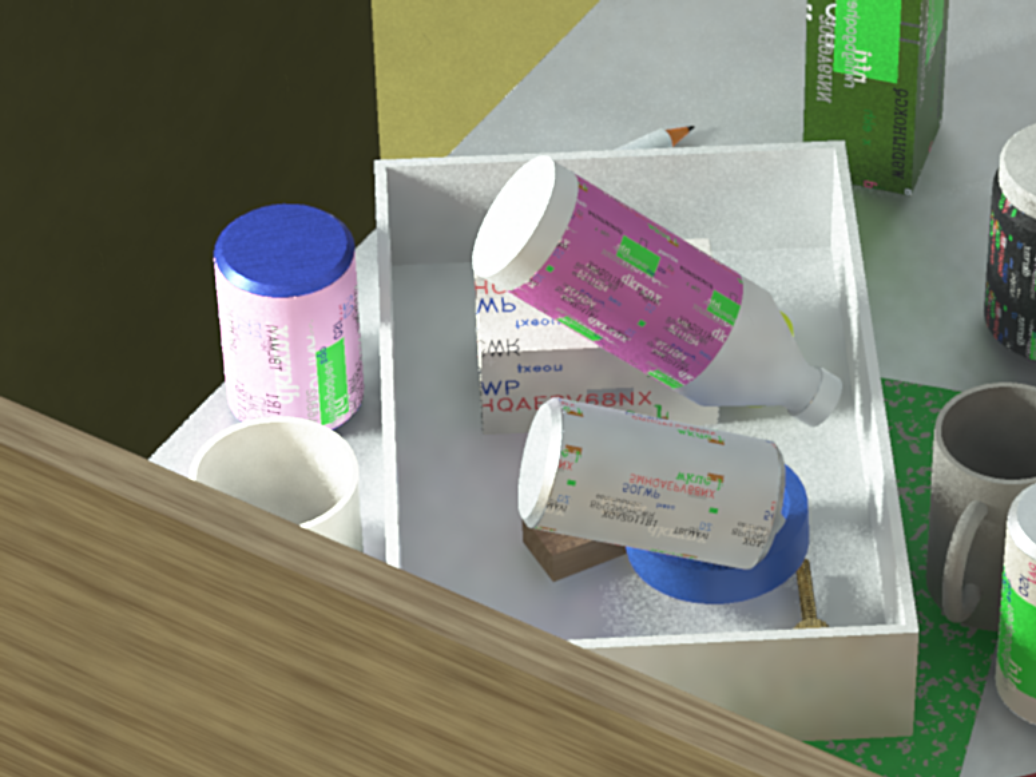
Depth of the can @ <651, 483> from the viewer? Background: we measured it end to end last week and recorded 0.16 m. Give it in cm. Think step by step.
Physical size = 16.0 cm, as given
Endpoints: (522, 458), (781, 510)
Size in pixels = sqrt((781 - 522)^2 + (510 - 458)^2) = 264 px
Focal length: about 4330 px
Distance = focal length * physical size / size in pixels = 4330 * 16.0 / 264 = 262.4 cm
